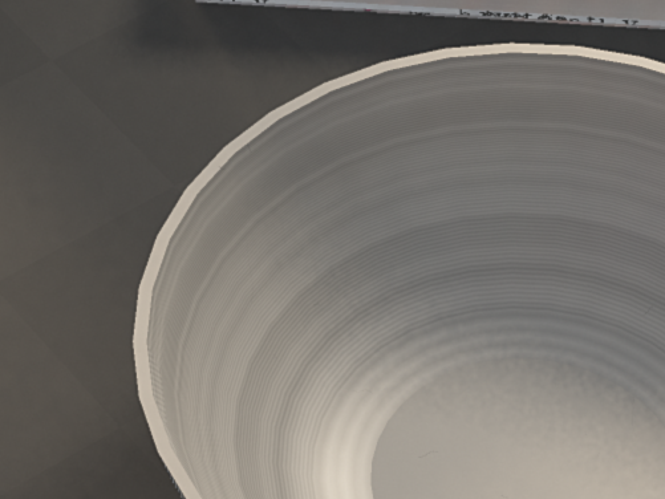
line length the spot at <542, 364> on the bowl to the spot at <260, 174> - 8.3 centimetres
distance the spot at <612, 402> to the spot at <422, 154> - 7.5 centimetres
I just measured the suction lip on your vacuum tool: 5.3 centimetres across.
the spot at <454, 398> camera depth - 81.2 centimetres
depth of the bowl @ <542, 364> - 82 centimetres
